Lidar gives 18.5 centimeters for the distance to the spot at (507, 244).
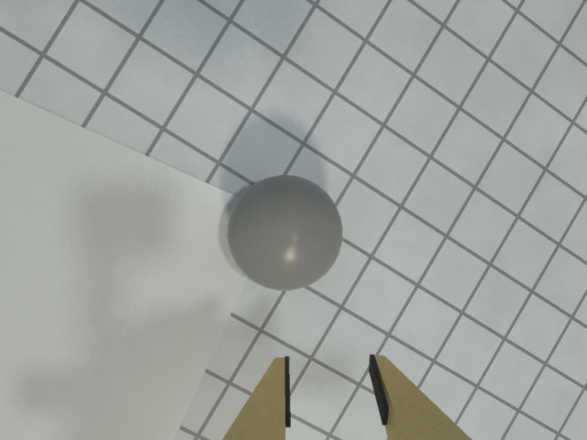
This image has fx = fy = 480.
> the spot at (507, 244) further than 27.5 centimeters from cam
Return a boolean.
False
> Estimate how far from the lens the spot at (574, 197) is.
18.9 centimeters.
